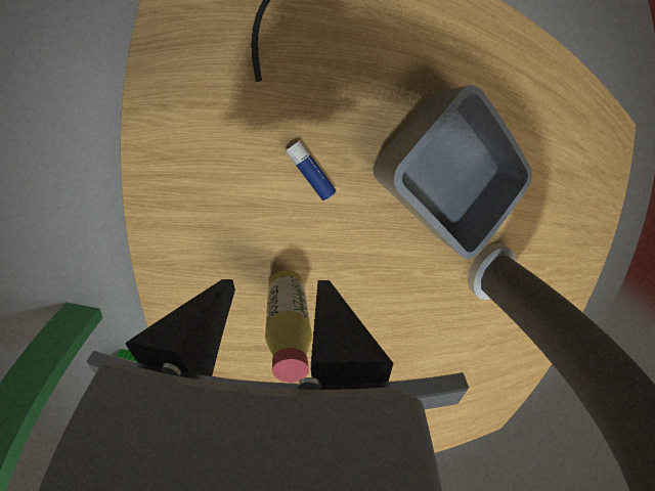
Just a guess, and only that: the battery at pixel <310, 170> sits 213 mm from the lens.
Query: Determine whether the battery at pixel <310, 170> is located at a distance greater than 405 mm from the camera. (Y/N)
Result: N.
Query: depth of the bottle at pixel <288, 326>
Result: 226 mm.
